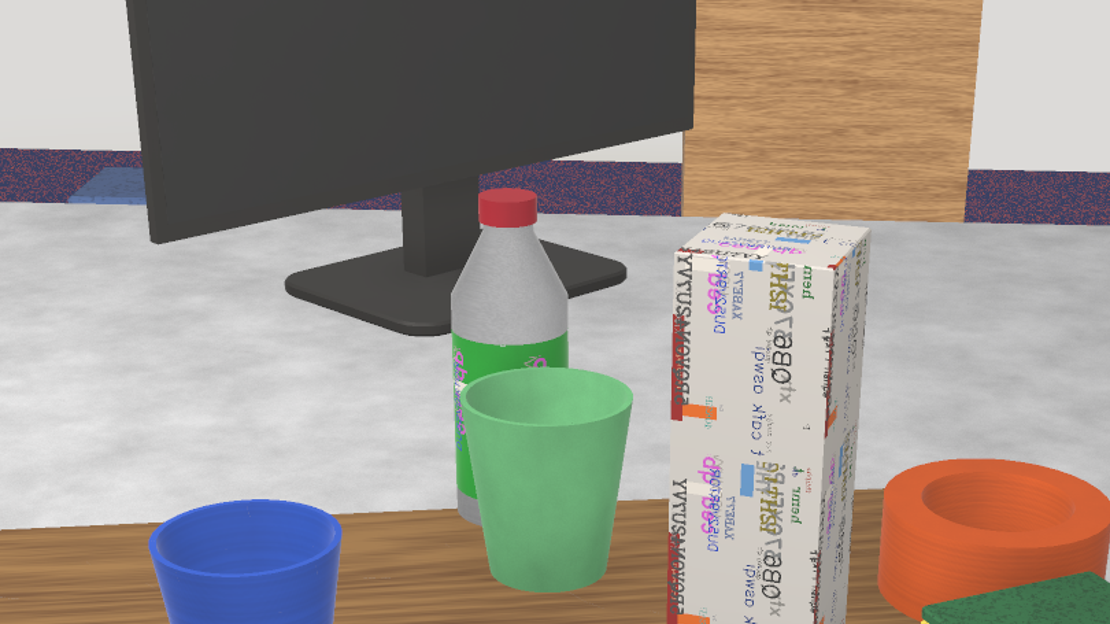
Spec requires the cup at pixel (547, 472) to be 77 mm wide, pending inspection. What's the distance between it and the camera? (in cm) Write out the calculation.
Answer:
Real span ≈ 7.1 cm
Opposite edges: (474, 480), (620, 480)
Apparent span = 620 - 474 = 146 px
Focal length ≈ 1870 px
Distance from the camera = focal length * real span / apparent span = 1870 * 7.1 / 146 = 90.9 cm
